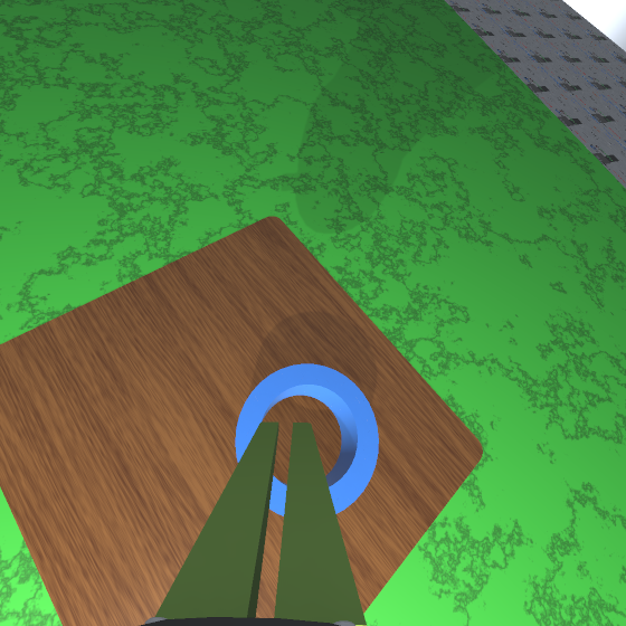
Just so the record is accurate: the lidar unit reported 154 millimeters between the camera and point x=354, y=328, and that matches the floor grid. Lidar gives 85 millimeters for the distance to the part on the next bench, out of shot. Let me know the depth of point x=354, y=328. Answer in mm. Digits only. 154
